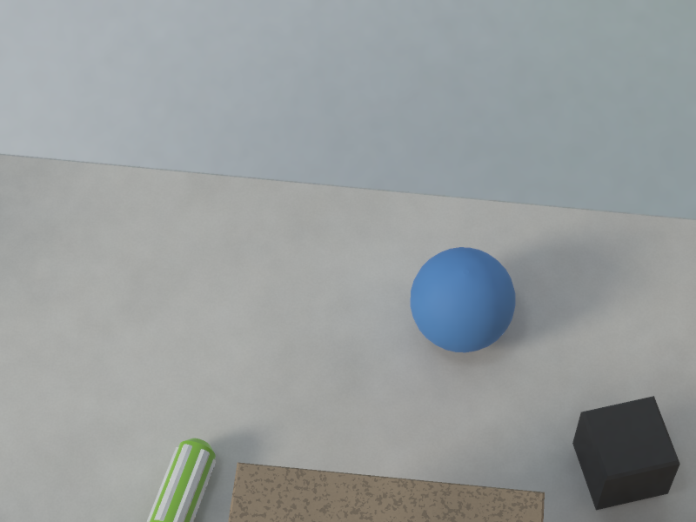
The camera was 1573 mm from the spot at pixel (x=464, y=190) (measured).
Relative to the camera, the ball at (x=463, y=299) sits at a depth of 651 mm.
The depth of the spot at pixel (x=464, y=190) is 1573 mm.
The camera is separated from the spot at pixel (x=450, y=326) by 655 mm.
